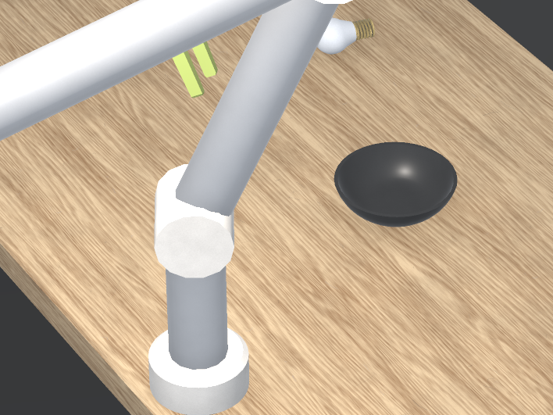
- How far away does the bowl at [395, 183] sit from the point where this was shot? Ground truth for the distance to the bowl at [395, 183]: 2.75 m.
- 2.75 m.
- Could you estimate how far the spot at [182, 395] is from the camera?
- 2.5 m.
